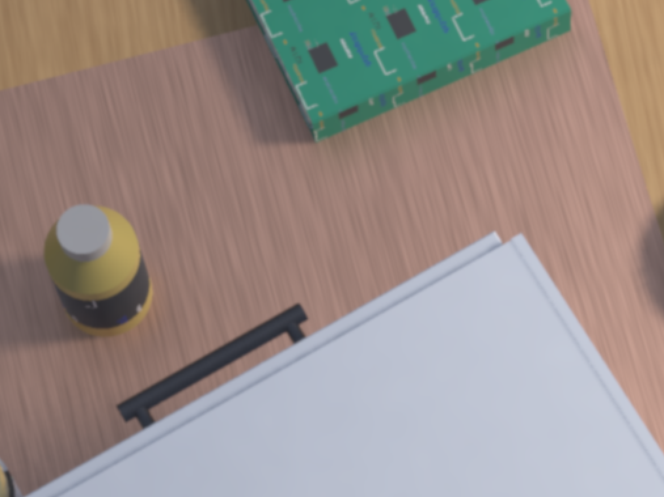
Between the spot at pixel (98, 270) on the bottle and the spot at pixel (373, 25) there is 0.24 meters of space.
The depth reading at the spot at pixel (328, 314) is 1.94 meters.
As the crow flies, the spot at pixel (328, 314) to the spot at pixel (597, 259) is 0.16 meters.
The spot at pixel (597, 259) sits 1.94 meters from the camera.
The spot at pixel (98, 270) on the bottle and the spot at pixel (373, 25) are 0.24 meters apart.
